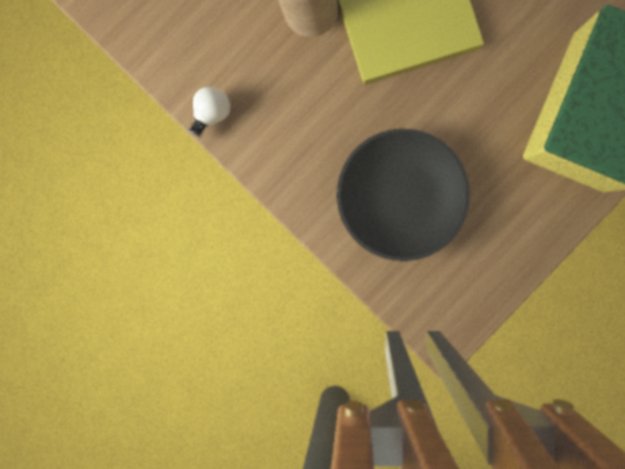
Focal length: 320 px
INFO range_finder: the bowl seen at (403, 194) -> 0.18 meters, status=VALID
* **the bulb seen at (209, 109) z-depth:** 0.18 meters
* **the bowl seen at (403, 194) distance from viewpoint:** 0.18 meters
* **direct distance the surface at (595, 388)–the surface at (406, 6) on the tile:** 0.83 meters
